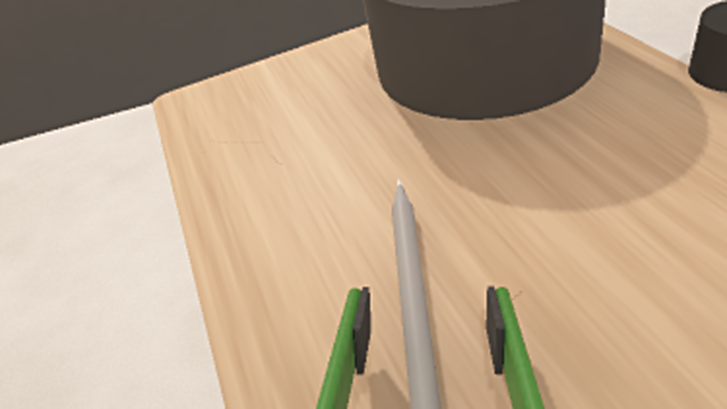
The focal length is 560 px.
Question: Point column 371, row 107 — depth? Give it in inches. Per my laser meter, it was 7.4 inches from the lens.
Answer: 7.4 inches.

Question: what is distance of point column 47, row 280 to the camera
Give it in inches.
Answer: 6.1 inches.

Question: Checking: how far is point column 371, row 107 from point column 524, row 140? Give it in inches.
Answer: 2.1 inches.

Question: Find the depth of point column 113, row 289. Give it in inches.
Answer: 5.8 inches.

